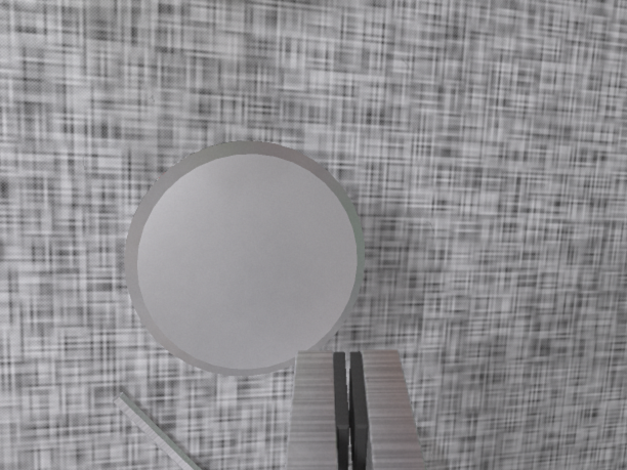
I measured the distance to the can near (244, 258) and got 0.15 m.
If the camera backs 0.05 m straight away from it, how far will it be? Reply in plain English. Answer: That comes to 0.2 m.
